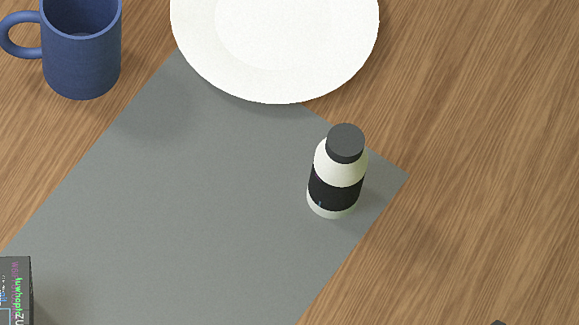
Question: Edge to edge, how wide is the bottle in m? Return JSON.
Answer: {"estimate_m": 0.04}

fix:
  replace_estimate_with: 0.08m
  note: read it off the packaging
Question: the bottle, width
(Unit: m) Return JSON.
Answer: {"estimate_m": 0.08}

